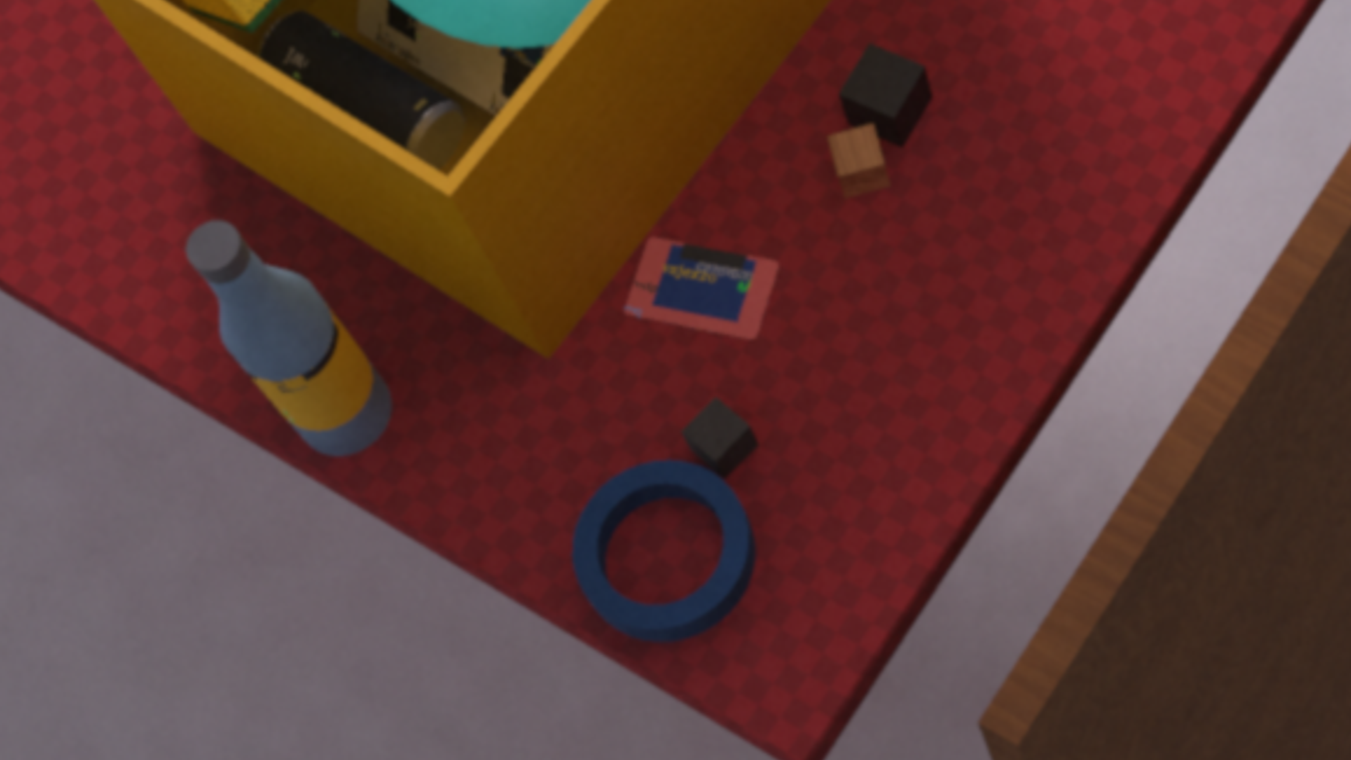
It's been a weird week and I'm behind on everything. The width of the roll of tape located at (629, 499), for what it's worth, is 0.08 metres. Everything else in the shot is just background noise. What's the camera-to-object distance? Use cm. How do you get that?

Real size ≈ 8.0 cm (as stated)
Endpoints: (585, 590), (744, 511)
Apparent size = √((744 − 585)² + (590 − 511)²) = 178 px
Focal length ≈ 2920 px
Distance = focal length × real size ÷ apparent size = 2920 × 8.0 ÷ 178 = 131.2 cm
